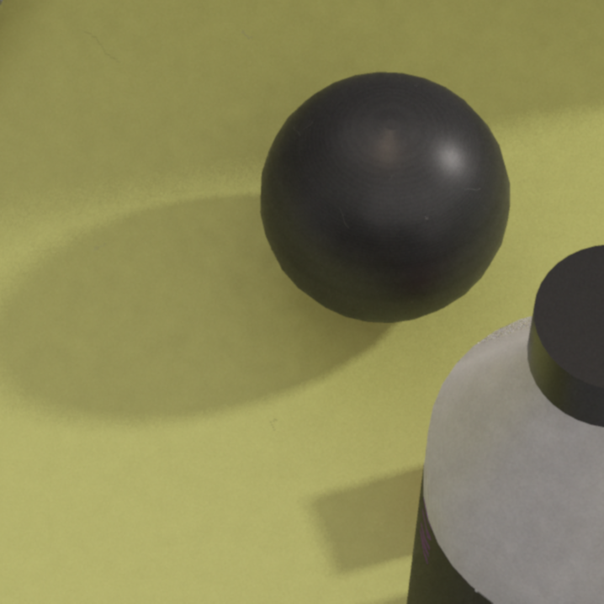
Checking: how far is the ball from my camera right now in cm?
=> About 66.5 cm
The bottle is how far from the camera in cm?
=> About 54.1 cm
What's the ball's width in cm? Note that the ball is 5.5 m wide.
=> 5.5 m can't be right. It looks like about 5.5 cm.
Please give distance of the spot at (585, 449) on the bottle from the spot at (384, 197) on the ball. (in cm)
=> About 13.7 cm
